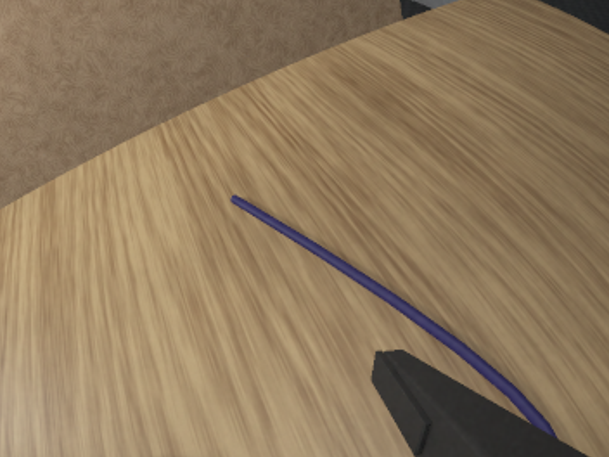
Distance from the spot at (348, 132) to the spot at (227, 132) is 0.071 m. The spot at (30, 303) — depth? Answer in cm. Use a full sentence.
The spot at (30, 303) has a depth from the camera of 18.3 cm.
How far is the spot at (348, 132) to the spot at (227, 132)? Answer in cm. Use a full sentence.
The segment joining the spot at (348, 132) and the spot at (227, 132) has a length of 7.1 cm.
